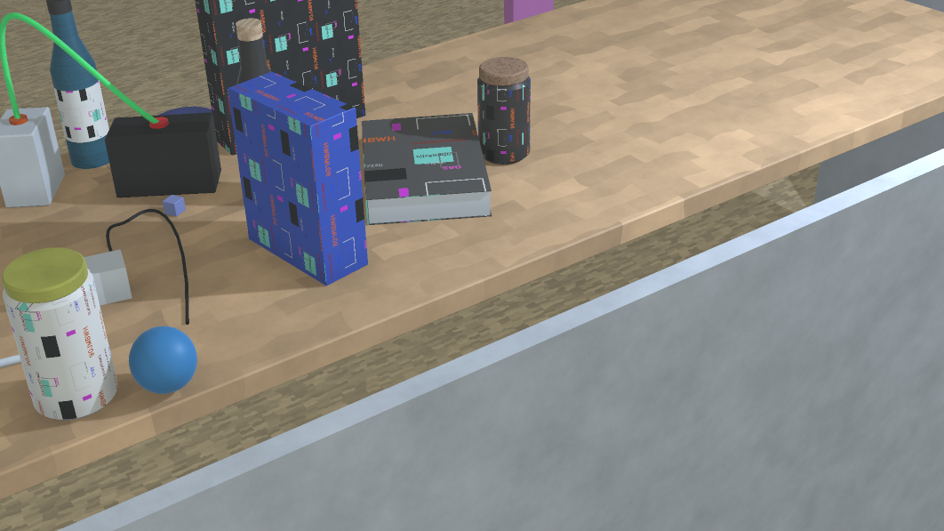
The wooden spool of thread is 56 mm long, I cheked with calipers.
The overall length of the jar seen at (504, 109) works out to 136 mm.
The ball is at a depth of 1107 mm.
